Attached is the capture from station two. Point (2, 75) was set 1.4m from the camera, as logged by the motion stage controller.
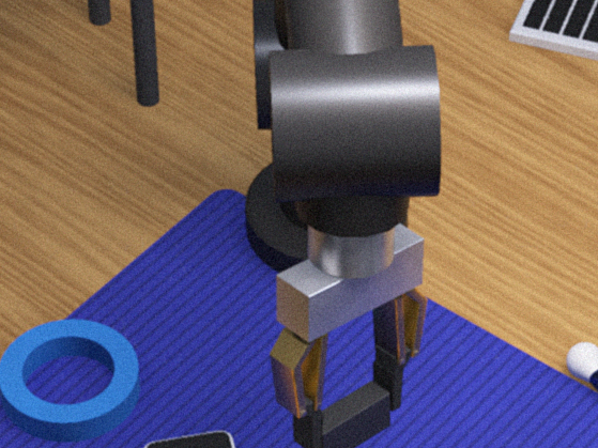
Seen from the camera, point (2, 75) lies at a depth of 1.4m.
